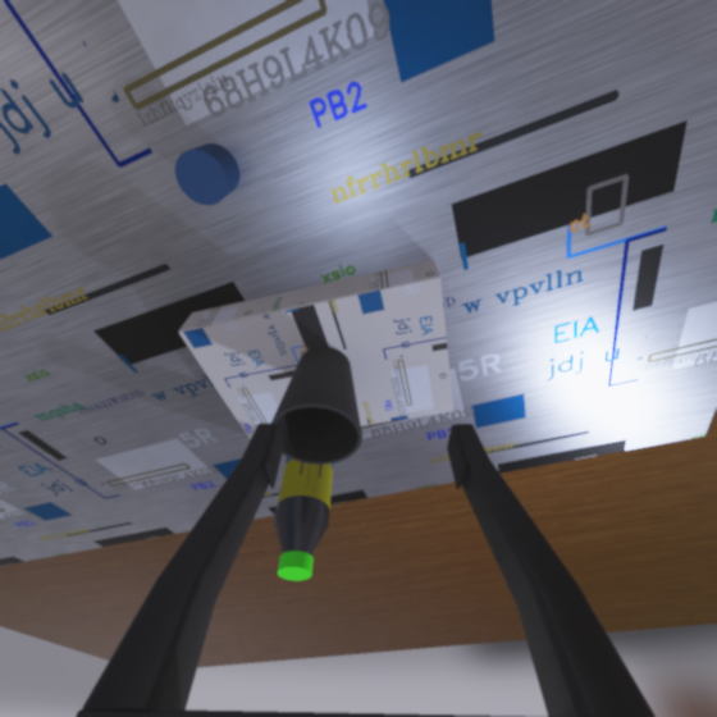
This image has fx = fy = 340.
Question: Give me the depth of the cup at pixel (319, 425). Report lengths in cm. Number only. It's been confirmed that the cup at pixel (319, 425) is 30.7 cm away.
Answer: 30.7

